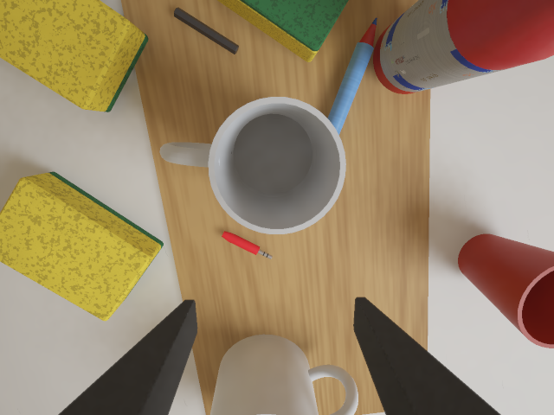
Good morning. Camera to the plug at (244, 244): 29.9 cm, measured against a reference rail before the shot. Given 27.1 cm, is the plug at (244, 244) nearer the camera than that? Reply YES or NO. NO
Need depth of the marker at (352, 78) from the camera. 26.1 cm
